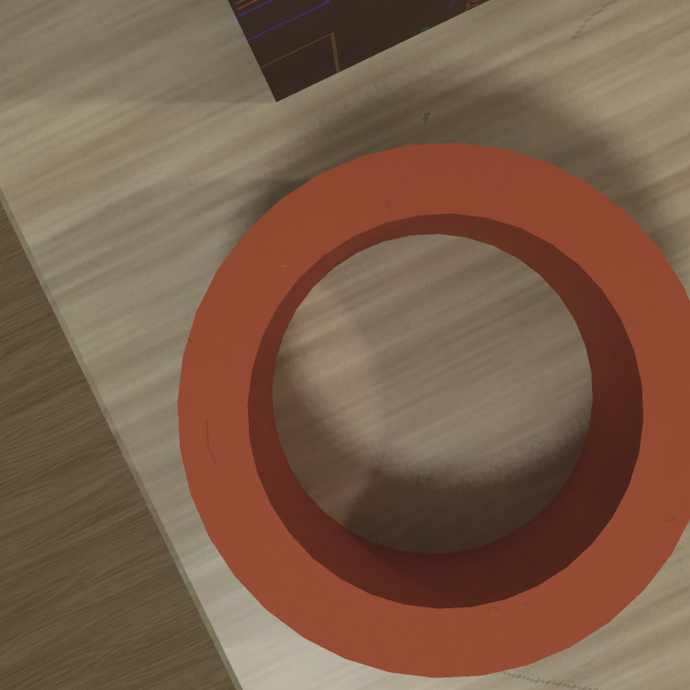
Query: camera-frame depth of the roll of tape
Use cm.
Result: I'd estimate 21.9 cm.
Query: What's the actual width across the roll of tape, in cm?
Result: I'd estimate 10.2 cm.
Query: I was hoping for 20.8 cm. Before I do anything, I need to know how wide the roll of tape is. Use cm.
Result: It's about 10.2 cm across.
